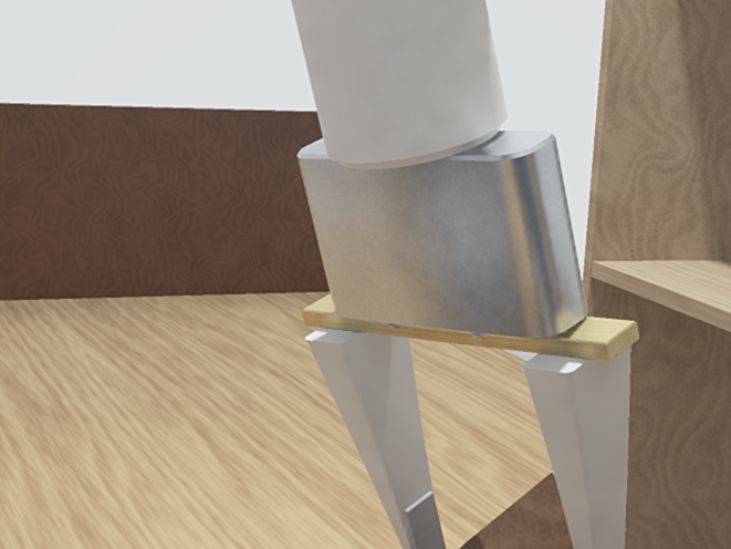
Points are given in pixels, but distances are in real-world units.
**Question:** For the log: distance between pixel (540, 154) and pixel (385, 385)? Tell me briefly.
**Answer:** Roughly 4.5 inches in a straight line.

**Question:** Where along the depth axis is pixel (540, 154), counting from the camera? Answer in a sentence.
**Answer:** That's 16.2 inches.

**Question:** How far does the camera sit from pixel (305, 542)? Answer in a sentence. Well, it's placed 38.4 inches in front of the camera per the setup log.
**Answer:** The answer is 38.4 inches.

